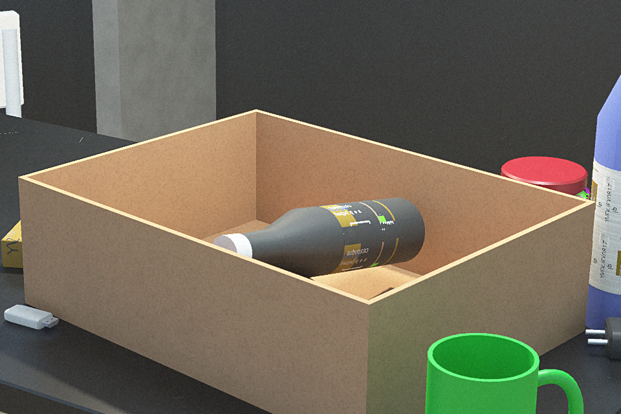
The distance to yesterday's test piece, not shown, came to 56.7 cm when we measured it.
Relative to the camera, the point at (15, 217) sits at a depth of 153.5 cm.
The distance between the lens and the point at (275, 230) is 121.3 cm.
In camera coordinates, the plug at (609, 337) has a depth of 122.7 cm.
